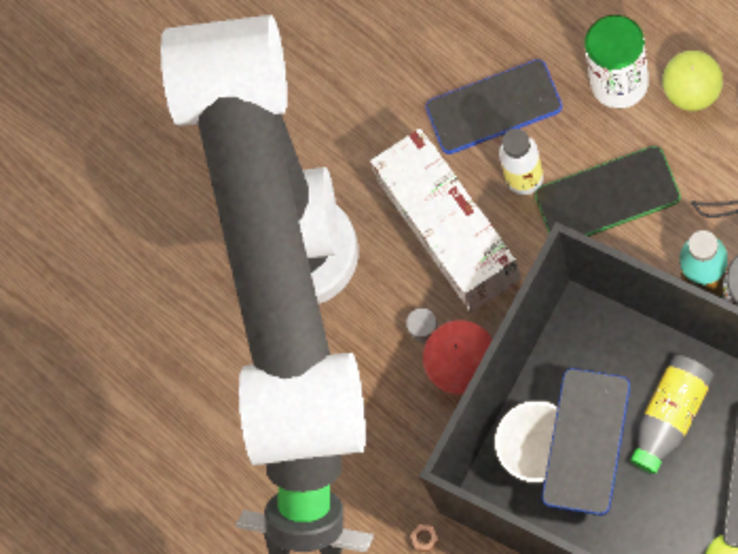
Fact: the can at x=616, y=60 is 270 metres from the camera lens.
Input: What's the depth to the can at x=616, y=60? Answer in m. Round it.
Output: Roughly 2.6 metres. The 270 metres figure must have the wrong number or unit.
